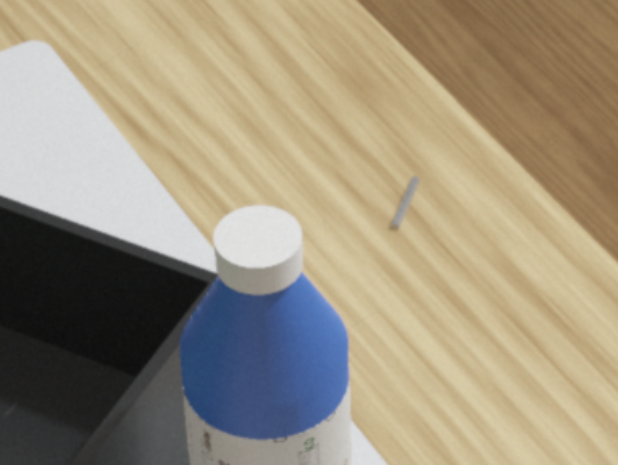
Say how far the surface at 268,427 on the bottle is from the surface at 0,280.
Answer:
approx. 207 mm
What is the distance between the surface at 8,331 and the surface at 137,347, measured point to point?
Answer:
approx. 65 mm
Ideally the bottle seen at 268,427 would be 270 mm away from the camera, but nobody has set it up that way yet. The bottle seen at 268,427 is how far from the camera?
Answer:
approx. 998 mm
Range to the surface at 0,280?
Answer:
approx. 1166 mm
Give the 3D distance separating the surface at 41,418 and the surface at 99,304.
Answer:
approx. 52 mm
